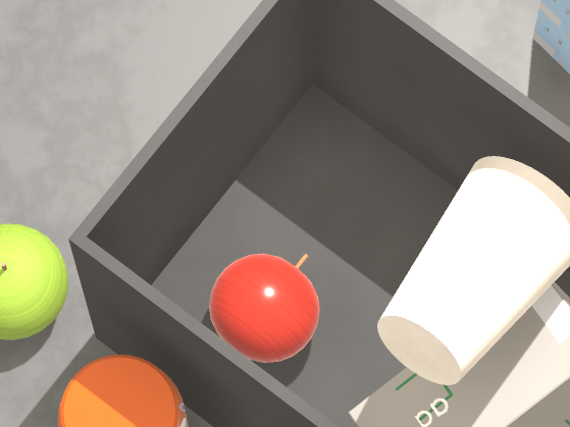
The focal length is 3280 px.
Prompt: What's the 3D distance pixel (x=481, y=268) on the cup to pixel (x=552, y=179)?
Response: around 0.08 m

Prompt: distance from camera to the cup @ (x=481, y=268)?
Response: around 1.68 m

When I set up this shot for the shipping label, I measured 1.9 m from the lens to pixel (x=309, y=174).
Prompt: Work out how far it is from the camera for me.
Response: 1.9 m

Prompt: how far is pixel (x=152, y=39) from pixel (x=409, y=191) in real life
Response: around 0.18 m

